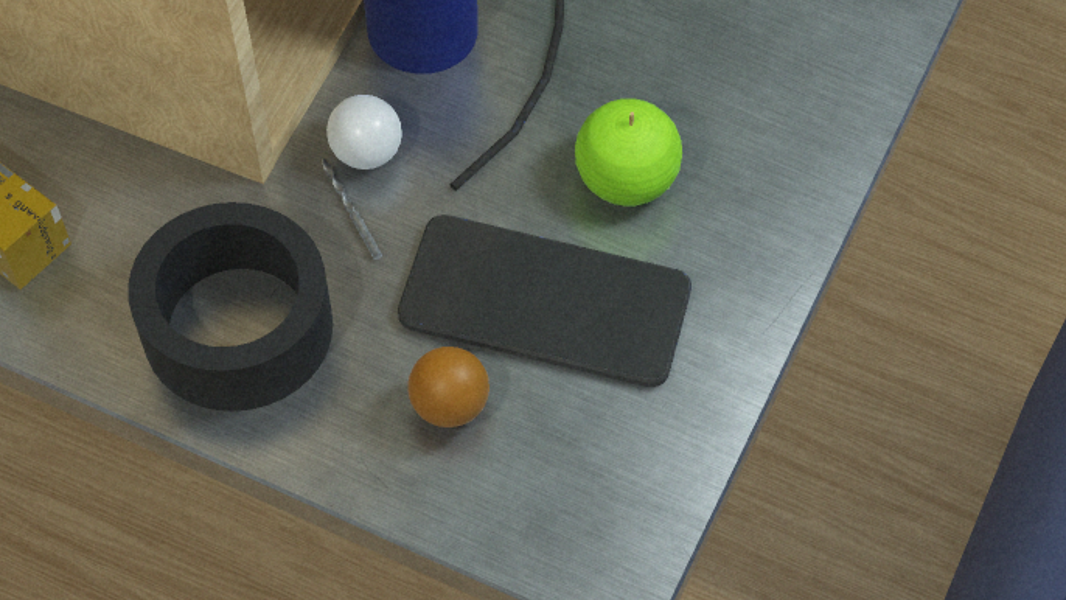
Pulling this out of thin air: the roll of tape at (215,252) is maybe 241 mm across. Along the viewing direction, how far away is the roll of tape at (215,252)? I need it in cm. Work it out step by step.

Actual size ~ 10.1 cm
Opposite edges: (137, 330), (326, 283)
Apparent size = sqrt((326 - 137)**2 + (330 - 283)**2) = 195 px
Focal length ~ 1990 px
Distance from the camera = focal length * actual size / apparent size = 1990 * 10.1 / 195 = 103.1 cm
